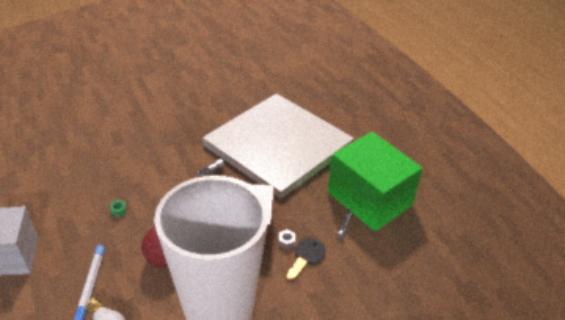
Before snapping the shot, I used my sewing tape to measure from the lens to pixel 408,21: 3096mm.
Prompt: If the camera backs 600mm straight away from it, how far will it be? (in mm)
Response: 3696mm.

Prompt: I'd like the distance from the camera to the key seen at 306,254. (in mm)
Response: 576mm.

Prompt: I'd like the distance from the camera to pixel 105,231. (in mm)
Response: 595mm.

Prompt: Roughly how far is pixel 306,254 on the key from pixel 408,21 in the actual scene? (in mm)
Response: 2762mm.

